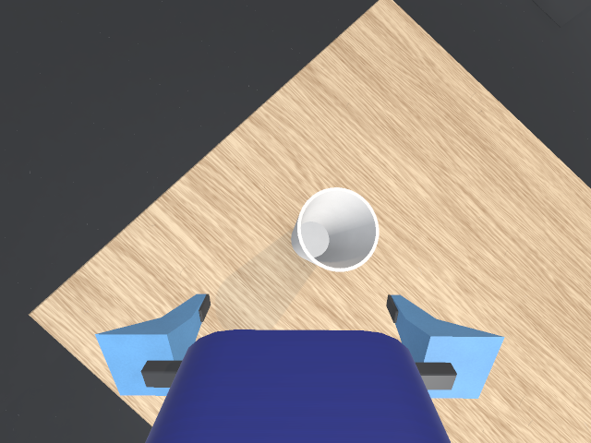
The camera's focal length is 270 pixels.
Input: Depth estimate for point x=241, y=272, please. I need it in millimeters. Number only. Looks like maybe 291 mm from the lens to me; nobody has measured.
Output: 316
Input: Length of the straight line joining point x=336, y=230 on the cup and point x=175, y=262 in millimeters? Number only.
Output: 190
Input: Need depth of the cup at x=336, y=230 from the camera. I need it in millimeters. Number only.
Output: 310
